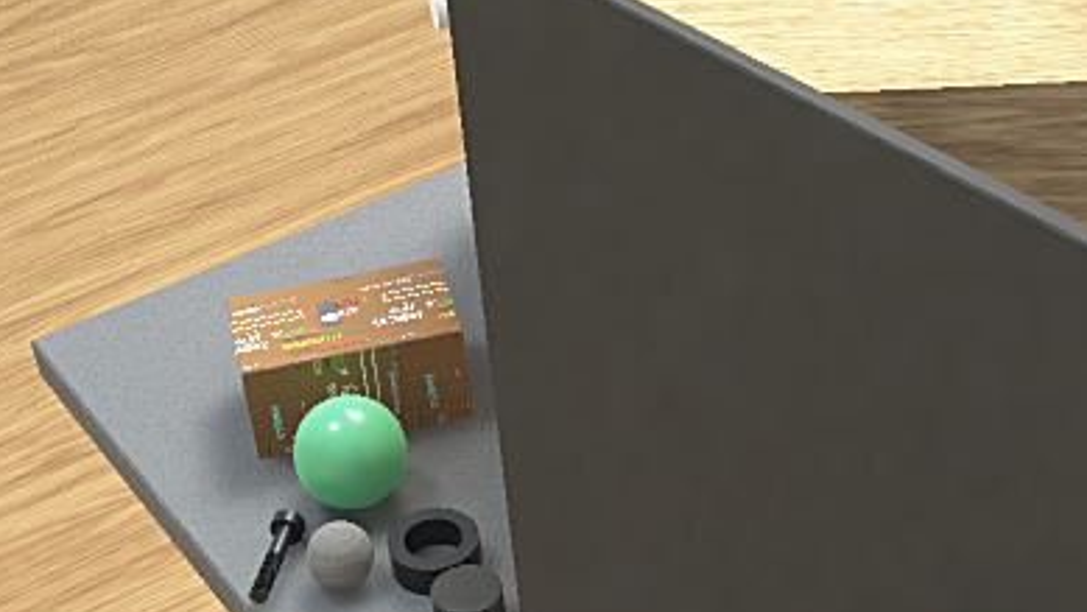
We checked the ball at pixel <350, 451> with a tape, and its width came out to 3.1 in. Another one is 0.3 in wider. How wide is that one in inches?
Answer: 3.4
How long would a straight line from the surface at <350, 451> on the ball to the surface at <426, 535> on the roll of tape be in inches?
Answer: 3
